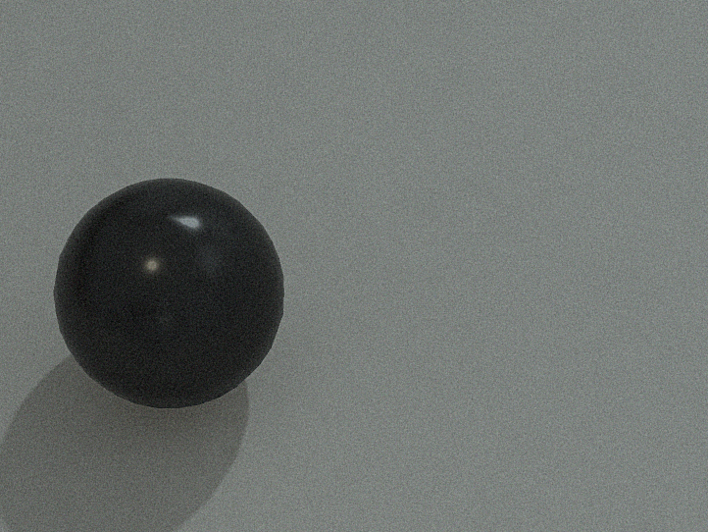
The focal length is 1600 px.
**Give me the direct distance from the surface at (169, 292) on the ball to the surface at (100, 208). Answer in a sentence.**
Measured point to point, the surface at (169, 292) on the ball and the surface at (100, 208) are 22 mm apart.

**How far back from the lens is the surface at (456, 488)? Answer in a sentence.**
The depth of the surface at (456, 488) is 276 mm.

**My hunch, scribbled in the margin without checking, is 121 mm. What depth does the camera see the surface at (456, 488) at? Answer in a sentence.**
The distance from the camera to the surface at (456, 488) is 276 mm.

